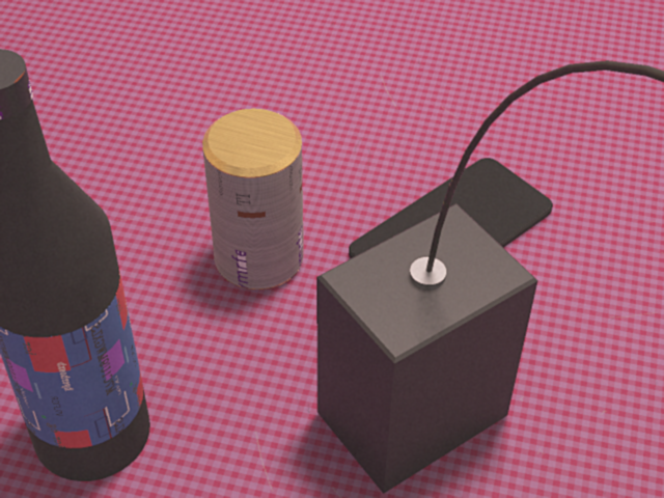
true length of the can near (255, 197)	131 mm
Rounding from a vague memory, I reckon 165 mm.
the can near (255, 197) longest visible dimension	131 mm
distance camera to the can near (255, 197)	741 mm
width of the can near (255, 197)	64 mm
